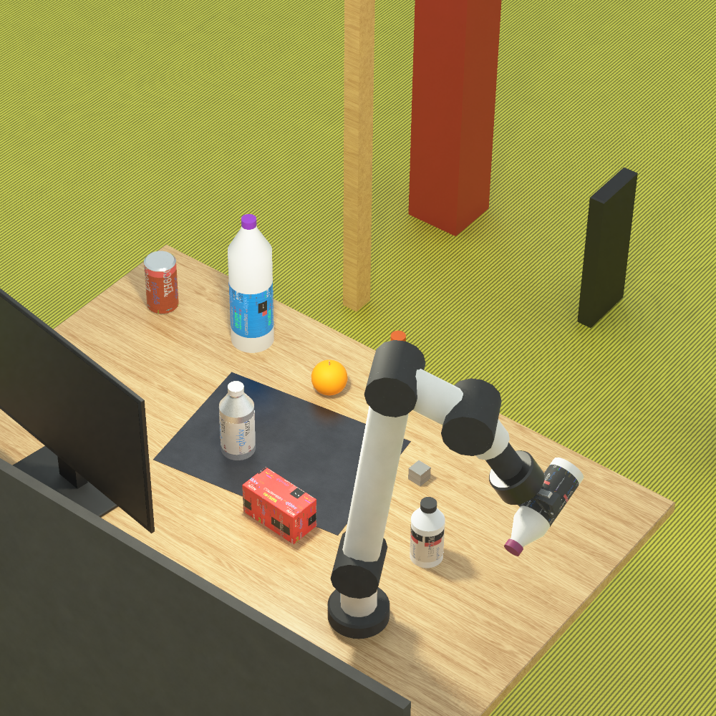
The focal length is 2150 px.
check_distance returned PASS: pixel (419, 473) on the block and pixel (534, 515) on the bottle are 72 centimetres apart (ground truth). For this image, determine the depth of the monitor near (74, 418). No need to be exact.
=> 506 centimetres
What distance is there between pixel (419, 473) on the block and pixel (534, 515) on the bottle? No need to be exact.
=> 72 centimetres
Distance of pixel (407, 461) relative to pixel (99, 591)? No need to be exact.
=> 91 centimetres
